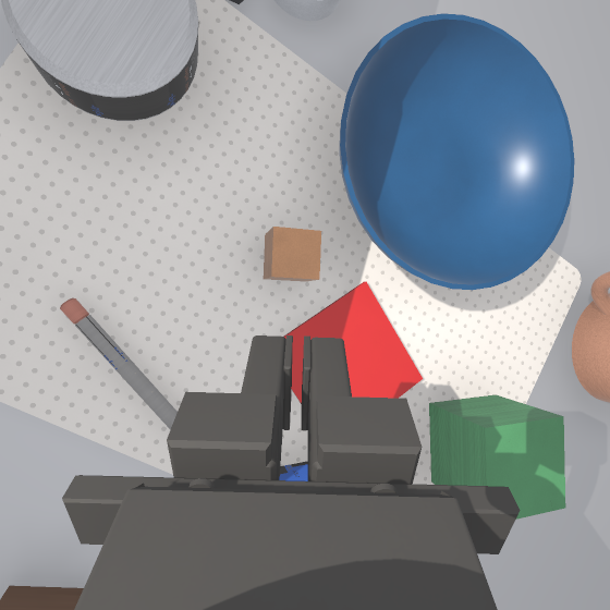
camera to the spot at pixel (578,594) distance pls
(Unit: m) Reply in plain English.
The camera is separated from the spot at pixel (578,594) by 0.311 m.
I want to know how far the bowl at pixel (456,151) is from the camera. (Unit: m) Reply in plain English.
Relative to the camera, the bowl at pixel (456,151) sits at a depth of 0.27 m.
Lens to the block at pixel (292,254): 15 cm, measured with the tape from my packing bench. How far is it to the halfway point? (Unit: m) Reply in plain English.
It works out to 0.075 m.
